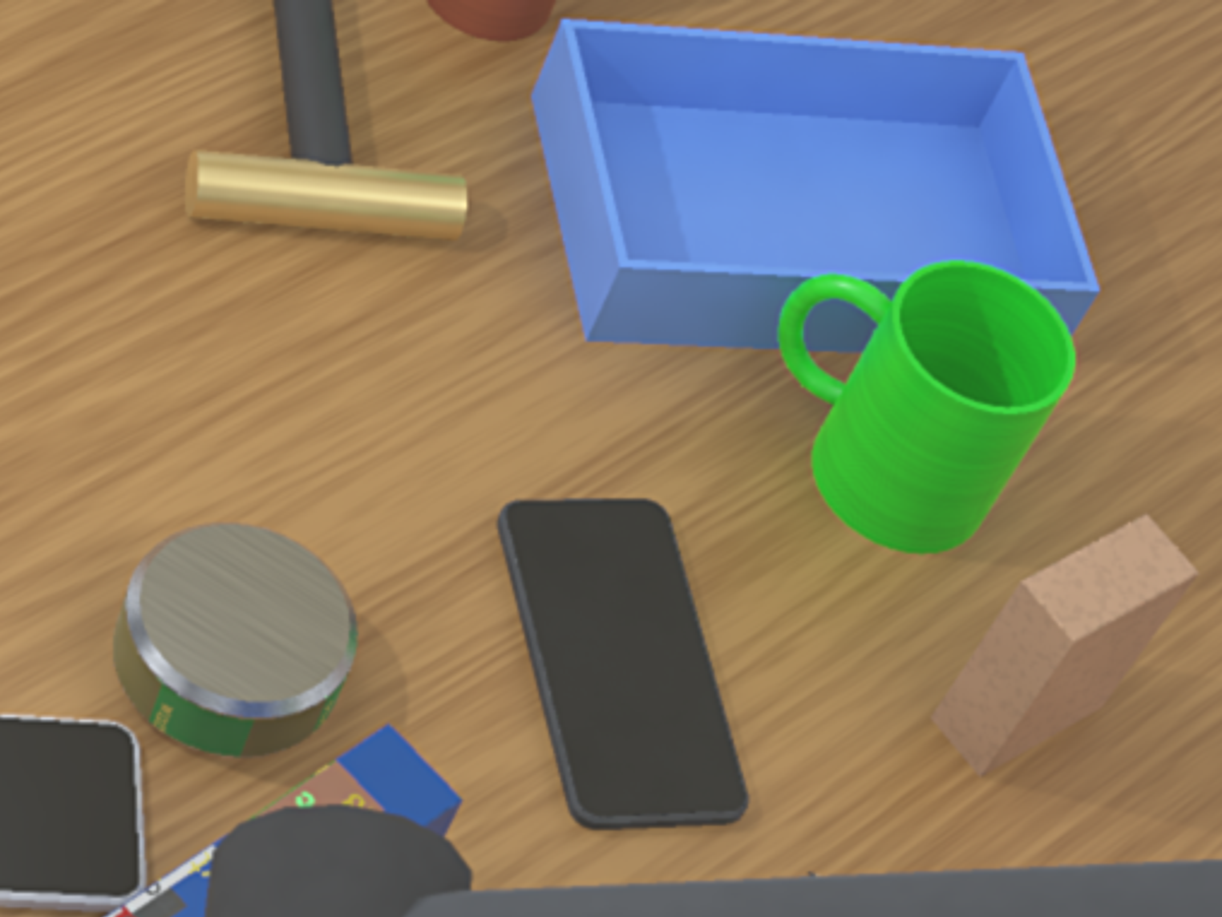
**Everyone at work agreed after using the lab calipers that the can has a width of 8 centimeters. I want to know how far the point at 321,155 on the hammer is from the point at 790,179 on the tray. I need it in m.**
0.21 metres

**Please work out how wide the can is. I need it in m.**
0.08 metres

